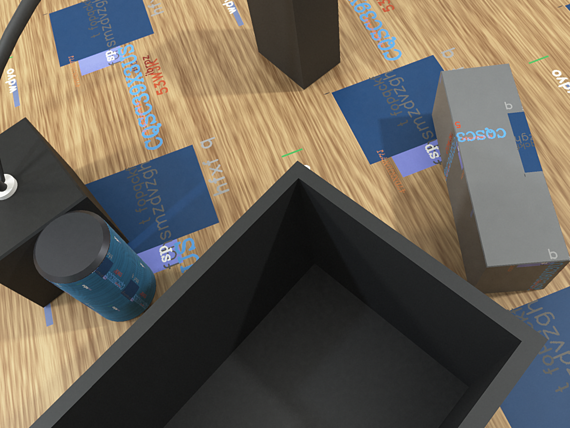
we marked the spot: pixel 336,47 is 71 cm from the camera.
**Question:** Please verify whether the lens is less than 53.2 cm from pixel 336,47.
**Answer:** Nope.

